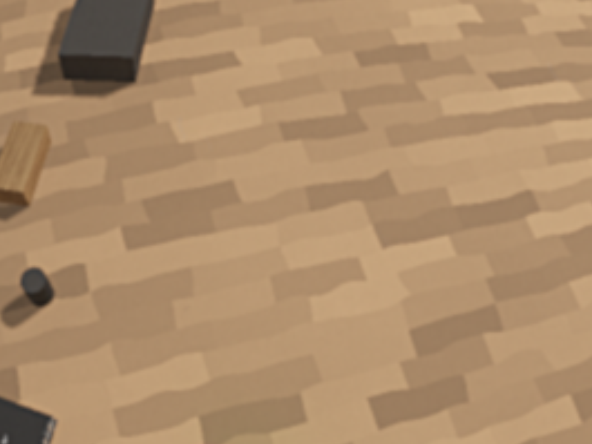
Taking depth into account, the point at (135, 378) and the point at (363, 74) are 27.5 cm apart.
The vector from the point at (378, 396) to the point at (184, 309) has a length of 12.9 cm.
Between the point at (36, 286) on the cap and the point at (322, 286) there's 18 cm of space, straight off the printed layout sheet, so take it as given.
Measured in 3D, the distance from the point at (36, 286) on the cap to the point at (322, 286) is 18 cm.
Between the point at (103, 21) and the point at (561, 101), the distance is 36.7 cm.
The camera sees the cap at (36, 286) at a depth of 41.3 cm.
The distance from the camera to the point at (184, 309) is 44 cm.
